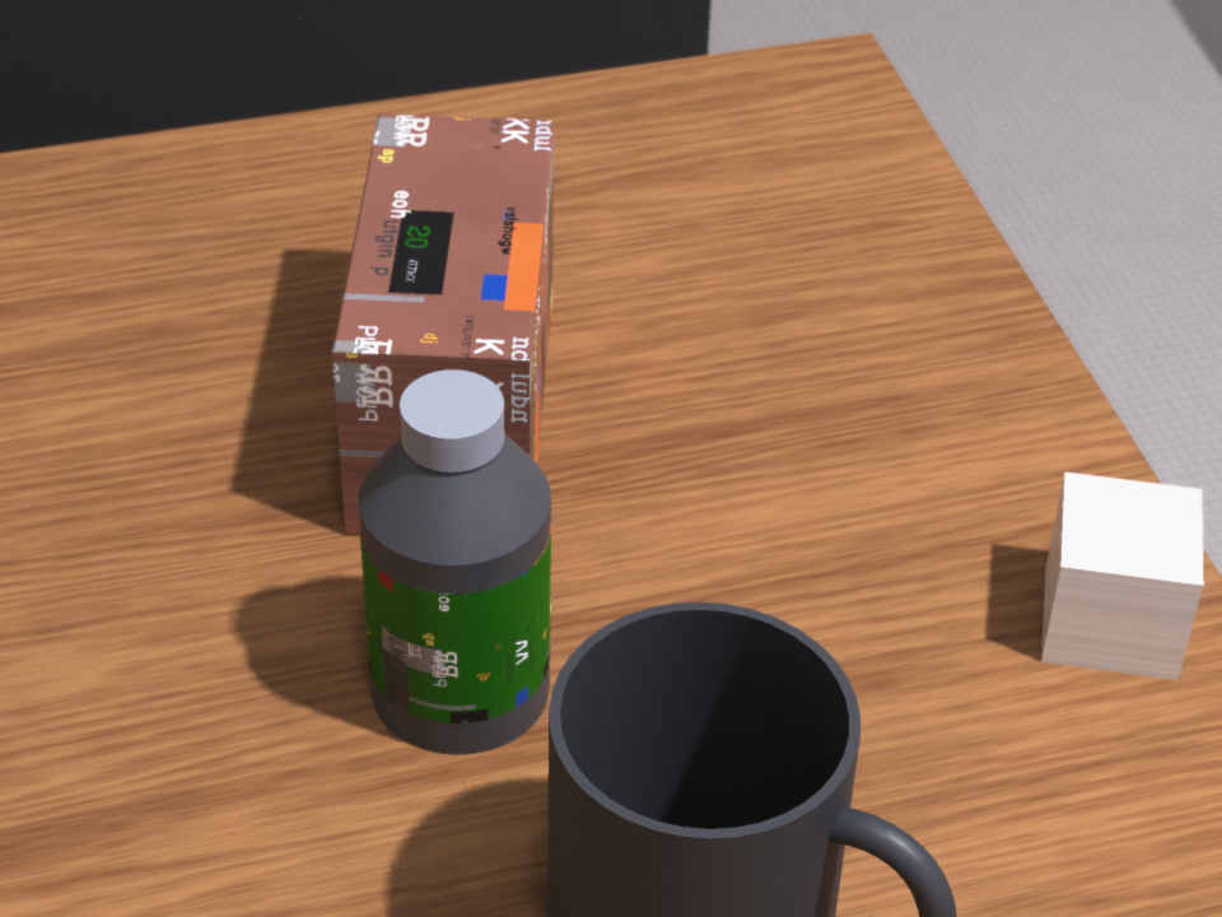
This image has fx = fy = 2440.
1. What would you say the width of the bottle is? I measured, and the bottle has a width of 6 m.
I think there's been a mix-up: it looks like 6 centimeters, not 6 m.
